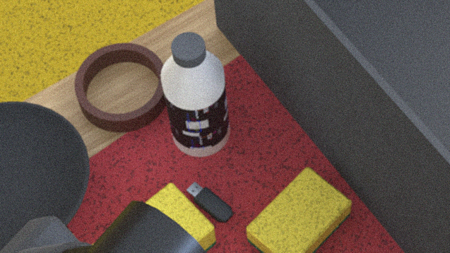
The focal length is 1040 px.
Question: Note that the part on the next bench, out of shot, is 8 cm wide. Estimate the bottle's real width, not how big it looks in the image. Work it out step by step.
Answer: Depth ≈ 95.8 cm
Opposite edges: (164, 98), (225, 90)
Size in the image = √((225 − 164)² + (98 − 90)²) = 62 px
Actual size = depth × size in the image / focal length = 95.8 × 62 / 1040 = 5.7 cm
